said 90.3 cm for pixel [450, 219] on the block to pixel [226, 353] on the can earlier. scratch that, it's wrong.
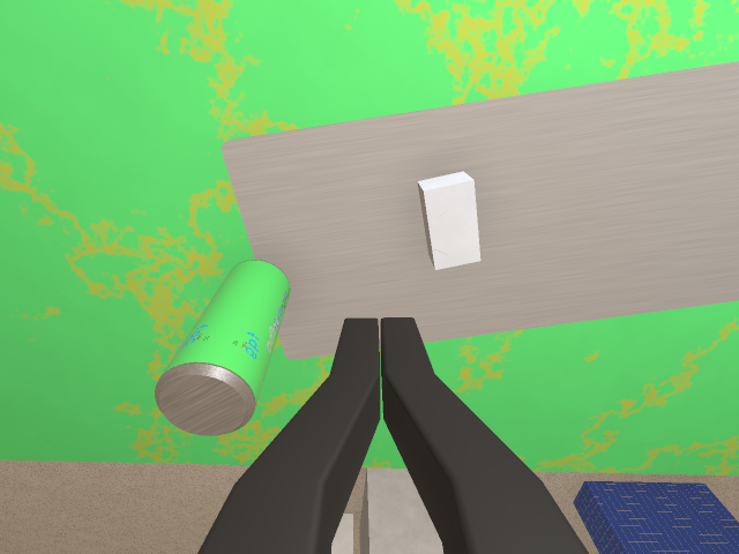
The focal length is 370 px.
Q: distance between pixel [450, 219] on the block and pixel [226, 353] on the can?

17.1 cm

